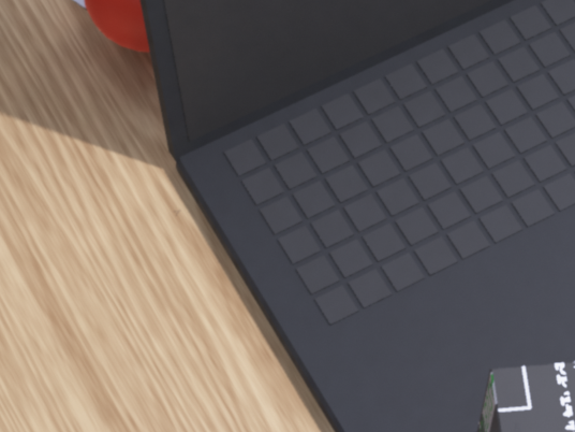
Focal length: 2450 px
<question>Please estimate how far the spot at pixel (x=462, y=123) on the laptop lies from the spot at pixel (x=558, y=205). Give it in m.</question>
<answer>0.07</answer>
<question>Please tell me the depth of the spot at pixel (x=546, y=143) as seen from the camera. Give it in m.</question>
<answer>1.26</answer>
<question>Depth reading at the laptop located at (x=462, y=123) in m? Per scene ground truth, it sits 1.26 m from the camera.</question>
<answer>1.26</answer>
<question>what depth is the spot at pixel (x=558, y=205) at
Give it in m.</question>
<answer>1.24</answer>
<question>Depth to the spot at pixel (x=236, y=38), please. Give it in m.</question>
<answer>1.21</answer>
